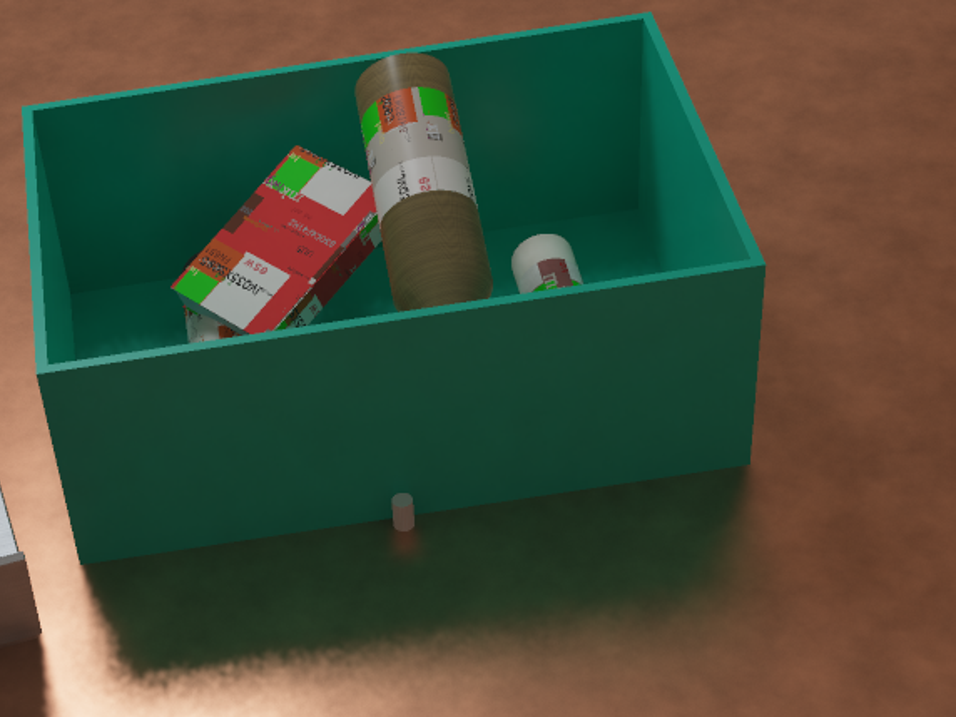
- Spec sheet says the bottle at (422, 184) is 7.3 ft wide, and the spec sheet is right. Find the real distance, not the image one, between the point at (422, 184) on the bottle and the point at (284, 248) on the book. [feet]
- 0.5 ft
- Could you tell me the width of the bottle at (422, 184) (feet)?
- Roughly 0.3 ft. The 7.3 ft figure must have the wrong number or unit.
